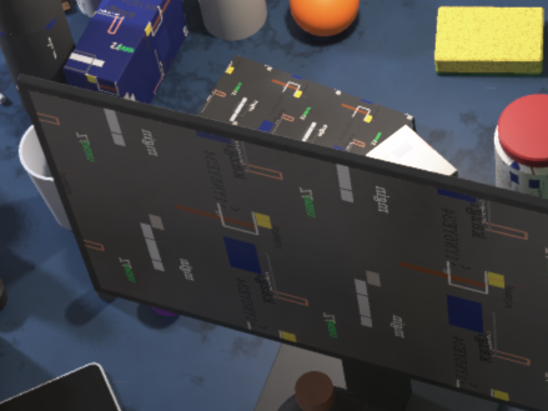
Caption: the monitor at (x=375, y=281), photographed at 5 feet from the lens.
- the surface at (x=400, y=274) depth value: 5 feet
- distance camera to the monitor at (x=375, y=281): 5 feet
